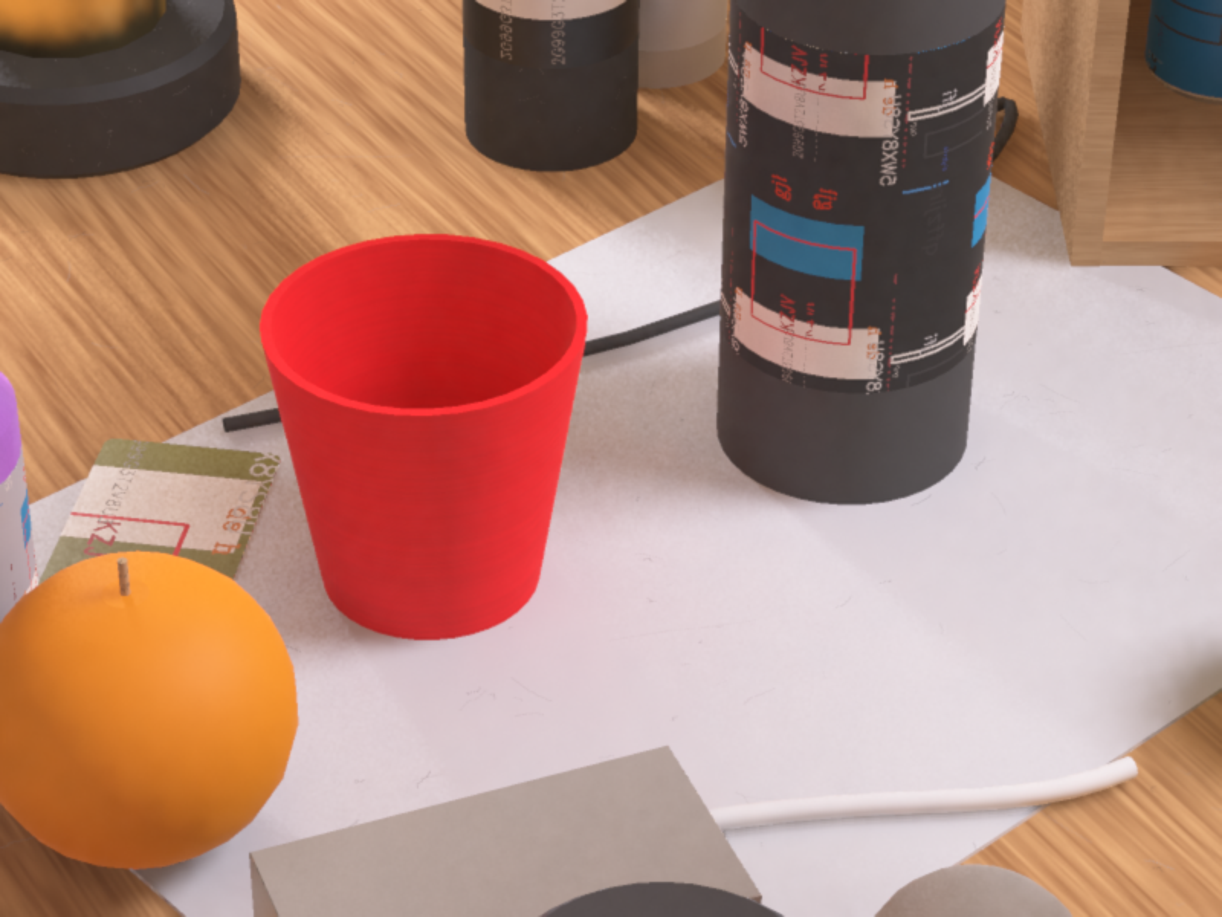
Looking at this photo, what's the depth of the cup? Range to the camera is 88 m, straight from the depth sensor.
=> About 87.8 centimetres, going by the photo. Is 88 m a typo?
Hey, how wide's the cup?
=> roughly 7.8 centimetres
